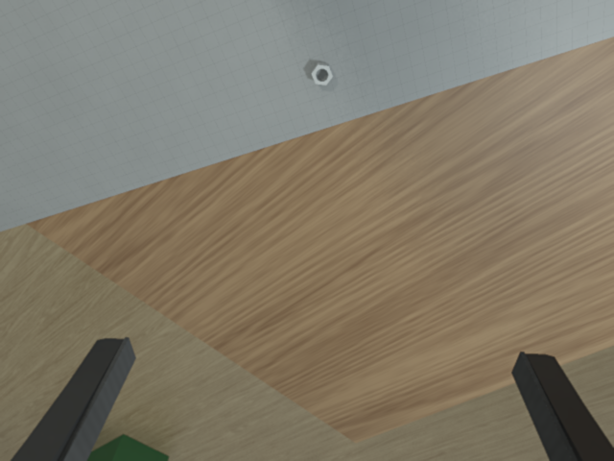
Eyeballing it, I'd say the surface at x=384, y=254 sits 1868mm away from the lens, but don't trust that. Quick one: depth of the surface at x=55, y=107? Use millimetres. 312mm
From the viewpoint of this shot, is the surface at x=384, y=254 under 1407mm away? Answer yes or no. yes
